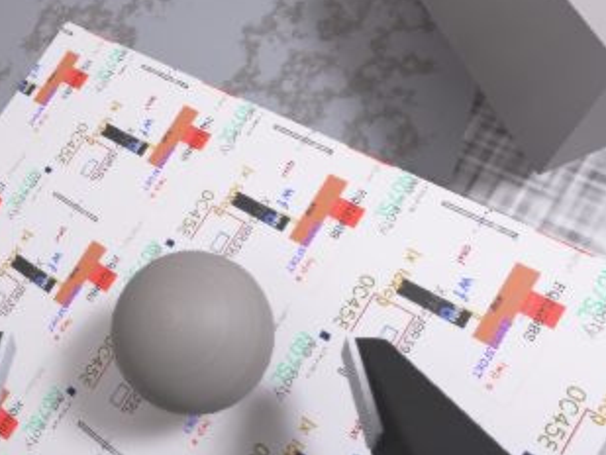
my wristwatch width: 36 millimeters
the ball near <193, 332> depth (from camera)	110 millimeters
